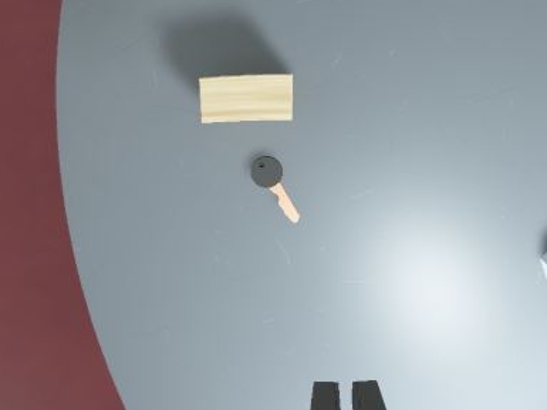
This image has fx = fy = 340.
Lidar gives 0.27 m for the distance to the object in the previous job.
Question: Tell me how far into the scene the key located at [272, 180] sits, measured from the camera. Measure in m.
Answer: Depth: 0.233 m.

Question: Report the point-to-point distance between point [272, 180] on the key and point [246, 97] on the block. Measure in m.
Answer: Straight line: 0.07 m.

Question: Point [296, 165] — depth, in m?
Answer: It's 0.231 m away.

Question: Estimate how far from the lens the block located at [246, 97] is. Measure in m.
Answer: 0.18 m from the camera.

